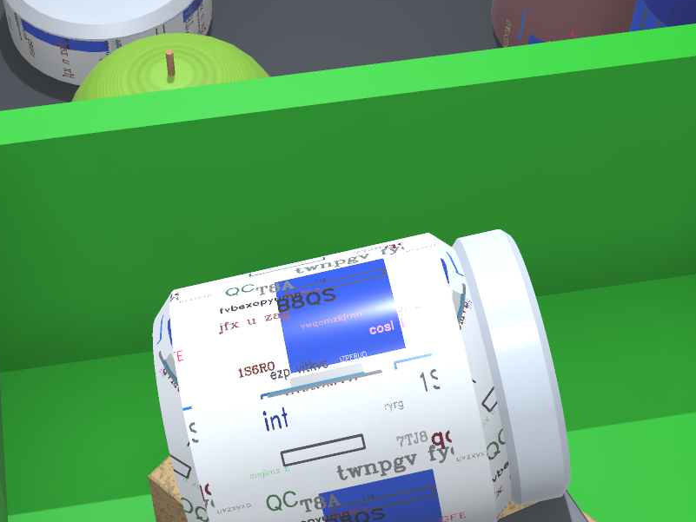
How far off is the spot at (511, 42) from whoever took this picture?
60.4 centimeters
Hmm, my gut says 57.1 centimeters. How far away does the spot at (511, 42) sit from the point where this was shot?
60.4 centimeters
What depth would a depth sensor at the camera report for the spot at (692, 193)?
50.7 centimeters
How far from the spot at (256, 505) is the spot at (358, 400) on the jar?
3.5 centimeters
